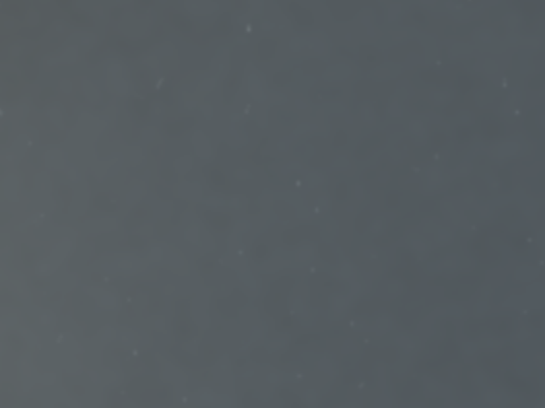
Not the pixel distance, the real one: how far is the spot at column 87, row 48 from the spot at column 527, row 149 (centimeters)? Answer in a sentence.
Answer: The Euclidean distance from the spot at column 87, row 48 to the spot at column 527, row 149 measures 33.7 centimetres.
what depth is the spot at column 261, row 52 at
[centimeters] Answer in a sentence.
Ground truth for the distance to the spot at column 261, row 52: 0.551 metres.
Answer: The distance between the lens and the spot at column 261, row 52 is 55.1 centimetres.
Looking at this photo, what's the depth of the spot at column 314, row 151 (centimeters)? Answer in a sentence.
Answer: The distance from the camera to the spot at column 314, row 151 is 60.8 centimetres.
